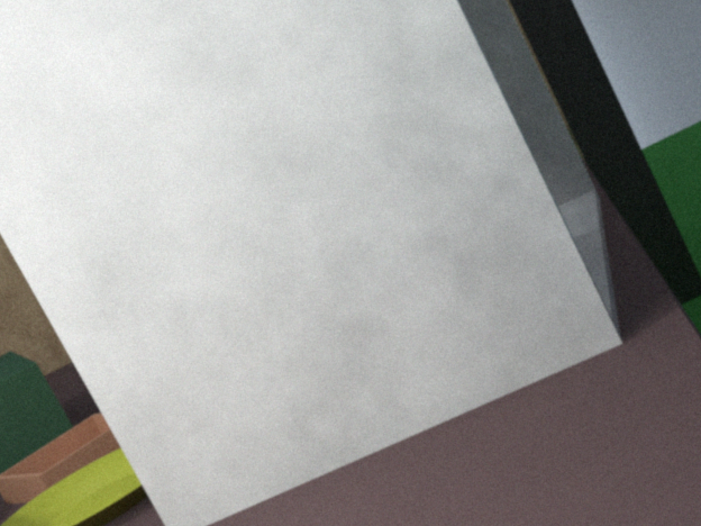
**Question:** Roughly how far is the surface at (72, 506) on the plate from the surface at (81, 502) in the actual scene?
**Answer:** ~0.4 inches

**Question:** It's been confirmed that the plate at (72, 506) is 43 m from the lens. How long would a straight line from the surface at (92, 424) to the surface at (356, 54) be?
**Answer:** ~24.4 inches

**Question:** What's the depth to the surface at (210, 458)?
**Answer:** ~34.4 inches

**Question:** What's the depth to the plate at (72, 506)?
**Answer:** Roughly 43.3 inches. The 43 m figure must have the wrong number or unit.

